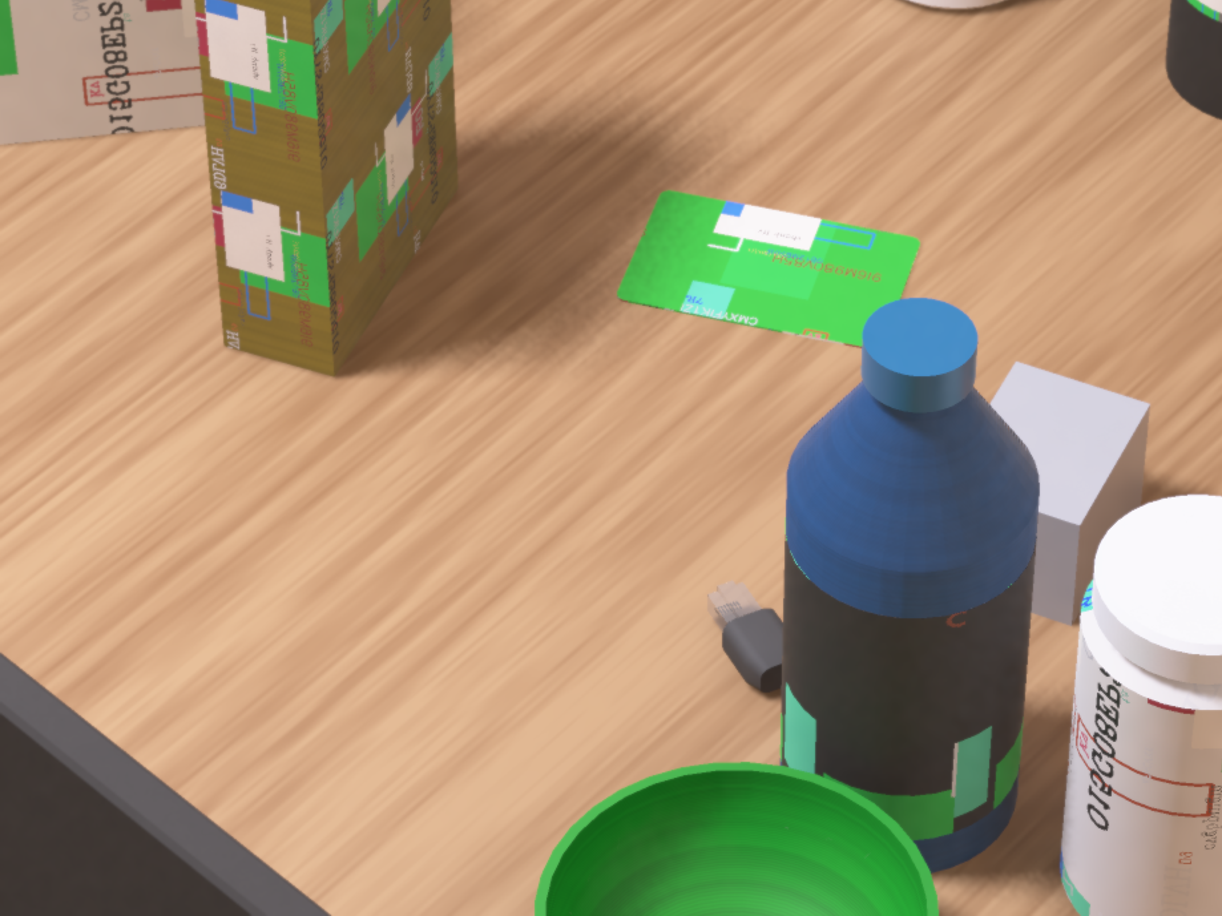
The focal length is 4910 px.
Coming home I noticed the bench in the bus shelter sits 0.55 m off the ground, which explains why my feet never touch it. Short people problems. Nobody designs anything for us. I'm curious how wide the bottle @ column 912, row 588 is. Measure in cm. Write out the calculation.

Distance from the camera: about 131.5 cm
Edges: (784, 576), (1032, 592)
Apparent size = sqrt((1032 - 784)^2 + (592 - 576)^2) = 249 px
True size = distance from the camera * apparent size / focal length = 131.5 * 249 / 4910 = 6.7 cm
